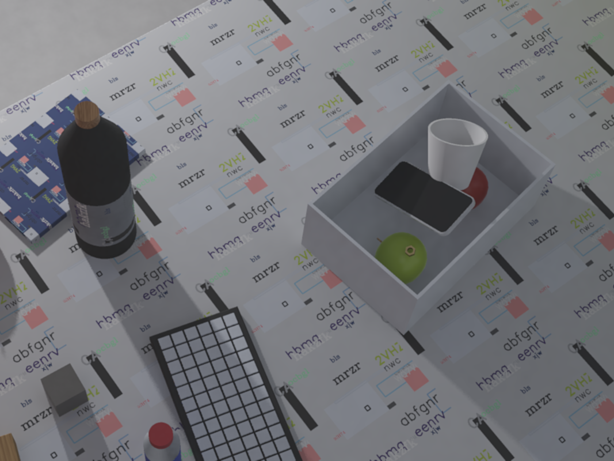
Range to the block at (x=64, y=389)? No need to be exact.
approx. 147 centimeters
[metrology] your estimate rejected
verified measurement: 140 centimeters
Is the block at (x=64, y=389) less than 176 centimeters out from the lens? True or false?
true
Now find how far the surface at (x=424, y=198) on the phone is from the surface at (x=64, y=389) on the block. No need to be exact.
approx. 53 centimeters
